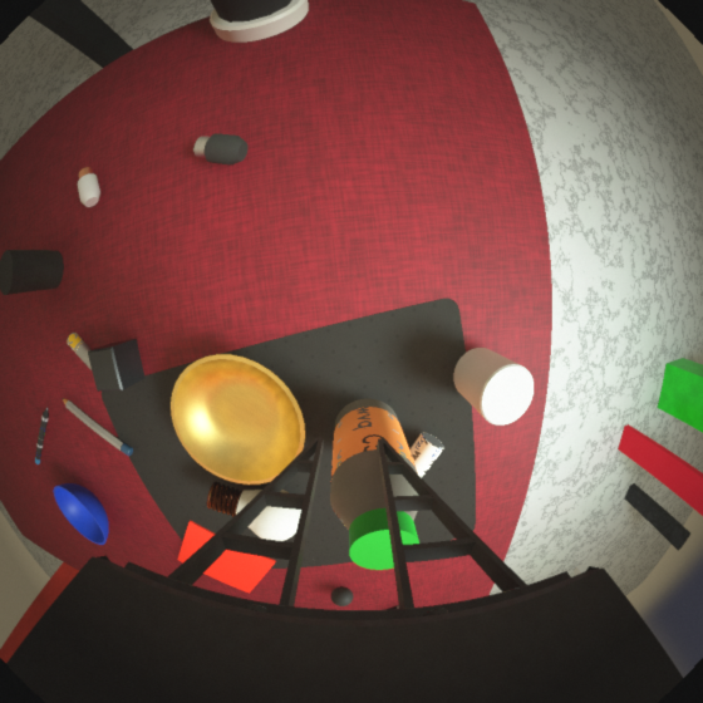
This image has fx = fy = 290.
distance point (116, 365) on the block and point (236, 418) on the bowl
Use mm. 104 millimeters
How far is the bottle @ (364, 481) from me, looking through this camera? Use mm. 124 millimeters
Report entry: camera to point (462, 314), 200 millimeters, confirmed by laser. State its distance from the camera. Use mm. 200 millimeters
